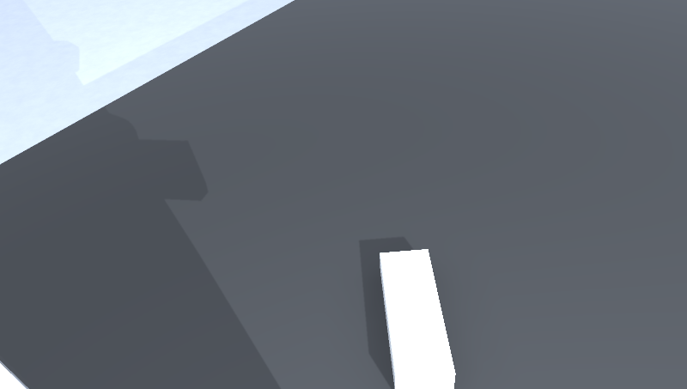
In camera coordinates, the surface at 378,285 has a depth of 13.9in.
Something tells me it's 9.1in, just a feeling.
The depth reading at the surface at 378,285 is 13.9in.
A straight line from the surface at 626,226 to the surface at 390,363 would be 7.9in long.
